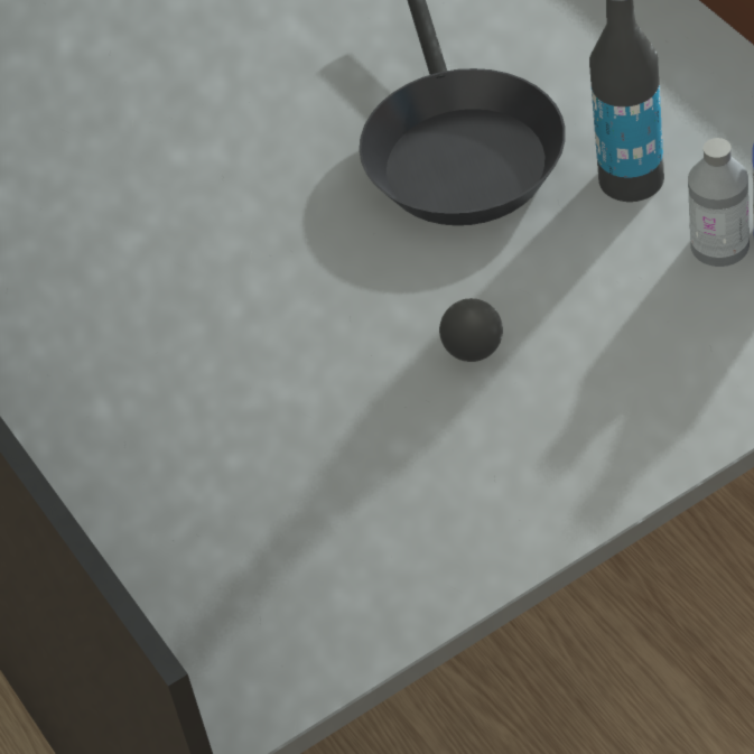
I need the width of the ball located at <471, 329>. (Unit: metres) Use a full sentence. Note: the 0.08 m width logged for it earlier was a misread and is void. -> Edge to edge, the ball located at <471, 329> spans 0.07m.
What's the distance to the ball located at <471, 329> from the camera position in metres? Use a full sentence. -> The ball located at <471, 329> has a depth from the camera of 2.58m.
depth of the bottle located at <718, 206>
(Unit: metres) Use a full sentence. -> Measured from the camera, the bottle located at <718, 206> is 2.63m away.
